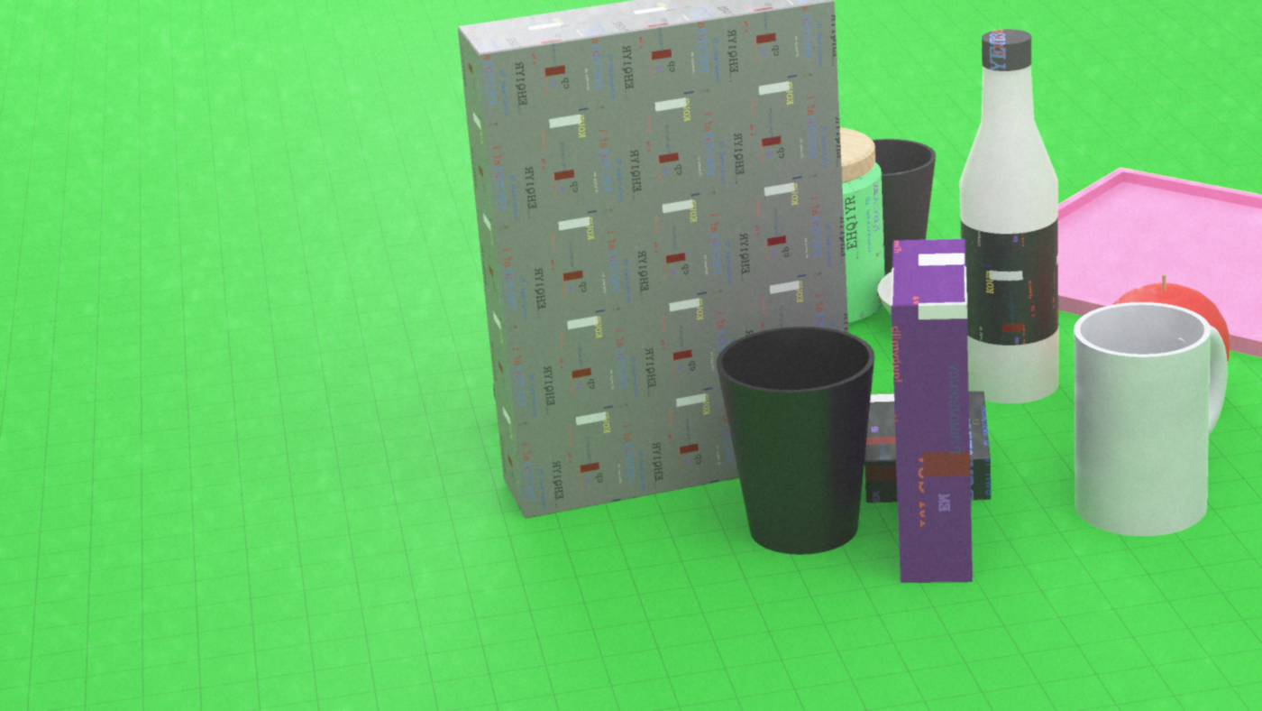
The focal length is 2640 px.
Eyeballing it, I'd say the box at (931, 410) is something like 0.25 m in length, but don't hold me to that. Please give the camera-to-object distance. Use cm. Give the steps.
True span ~ 18.9 cm
Endpoints: (927, 240), (935, 582)
Span in the image = sqrt((935 - 927)**2 + (582 - 240)**2) = 342 px
Distance = focal length * true span / span in the image = 2640 * 18.9 / 342 = 145.9 cm
